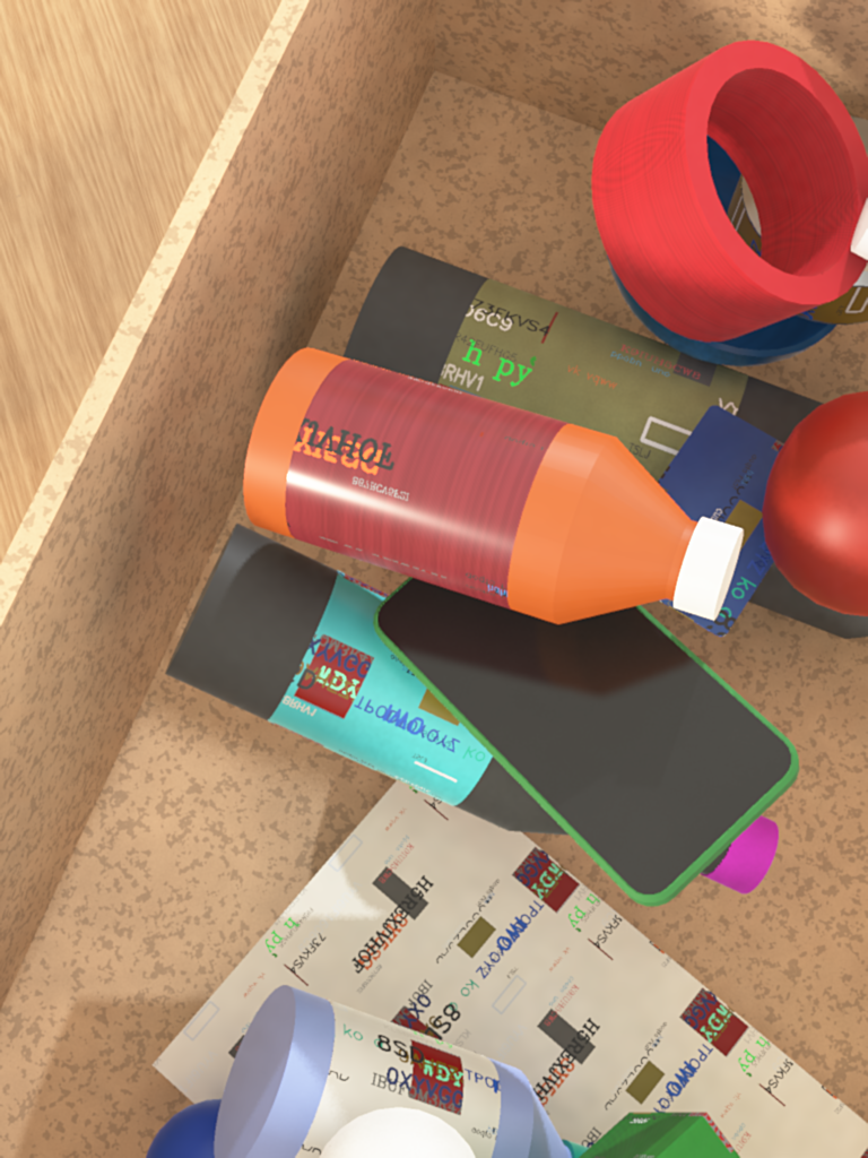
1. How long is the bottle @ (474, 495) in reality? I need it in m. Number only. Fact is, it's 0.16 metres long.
0.16
